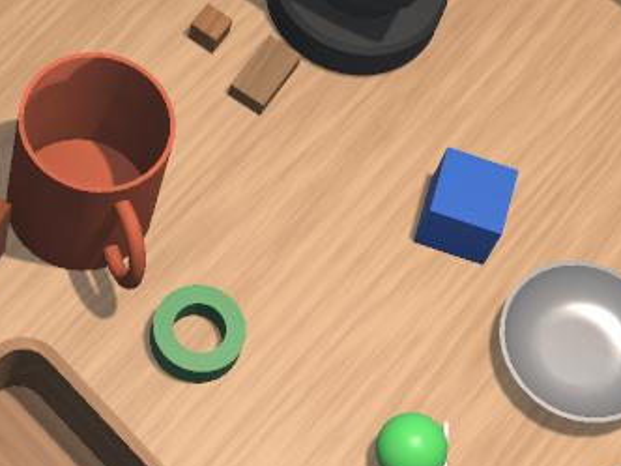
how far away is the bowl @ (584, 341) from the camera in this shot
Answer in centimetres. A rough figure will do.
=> 141 cm.
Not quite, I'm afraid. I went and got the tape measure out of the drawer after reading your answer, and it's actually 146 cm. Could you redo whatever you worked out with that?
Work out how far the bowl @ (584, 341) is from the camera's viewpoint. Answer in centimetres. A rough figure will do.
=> 146 cm.
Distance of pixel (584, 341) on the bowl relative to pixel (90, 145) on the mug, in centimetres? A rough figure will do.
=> 34 cm.
